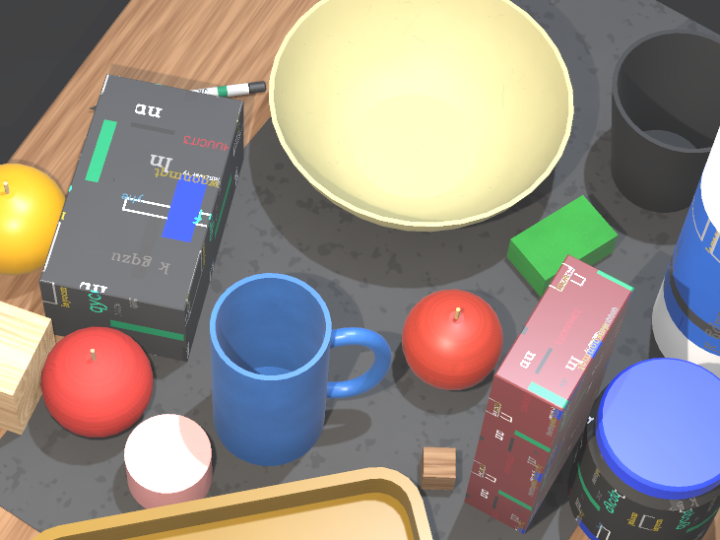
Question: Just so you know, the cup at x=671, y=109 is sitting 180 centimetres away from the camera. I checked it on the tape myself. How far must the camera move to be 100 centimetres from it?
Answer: 80 centimetres

